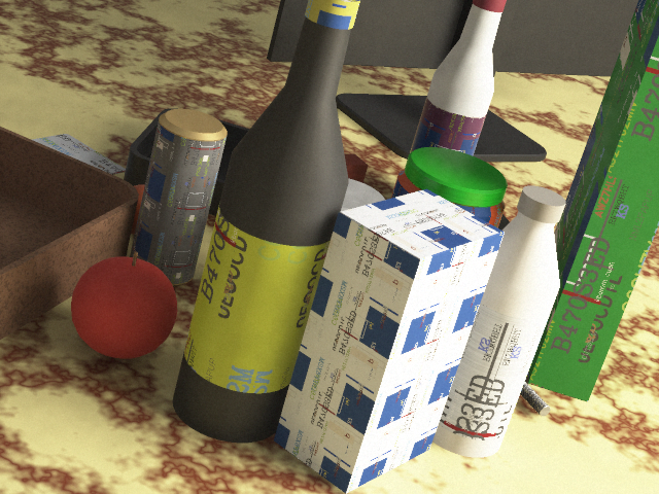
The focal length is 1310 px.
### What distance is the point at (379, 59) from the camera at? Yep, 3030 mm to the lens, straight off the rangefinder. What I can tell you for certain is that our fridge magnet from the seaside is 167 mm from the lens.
The scene depth at the point at (379, 59) is 3030 mm.

